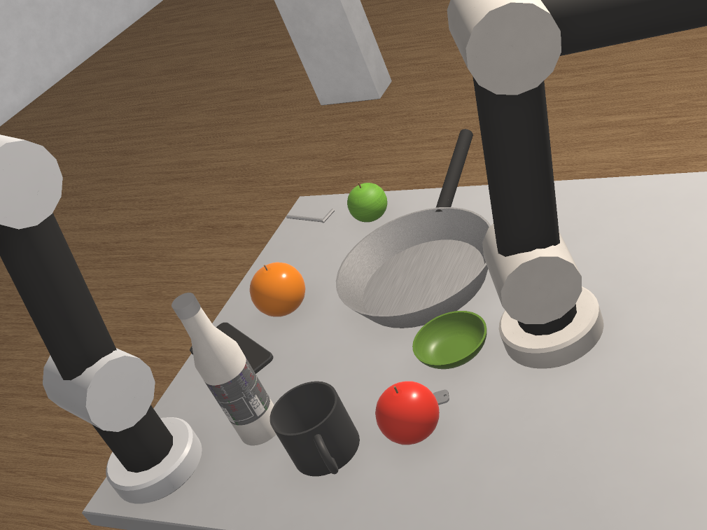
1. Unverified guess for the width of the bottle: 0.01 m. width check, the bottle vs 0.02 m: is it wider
Yes.
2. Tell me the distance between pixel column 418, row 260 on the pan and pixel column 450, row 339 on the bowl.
~0.2 m.
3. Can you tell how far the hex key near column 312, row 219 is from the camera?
~1.76 m.
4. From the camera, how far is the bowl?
~1.4 m.
